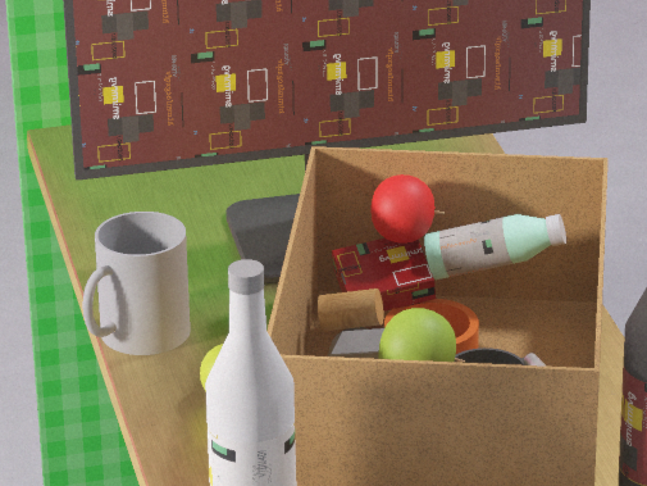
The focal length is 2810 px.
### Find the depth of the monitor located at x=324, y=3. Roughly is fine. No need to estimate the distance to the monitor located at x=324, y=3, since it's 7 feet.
7 feet.

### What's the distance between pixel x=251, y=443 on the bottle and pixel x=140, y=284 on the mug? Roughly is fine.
~1 foot.

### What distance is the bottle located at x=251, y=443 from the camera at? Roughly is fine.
~6 feet.

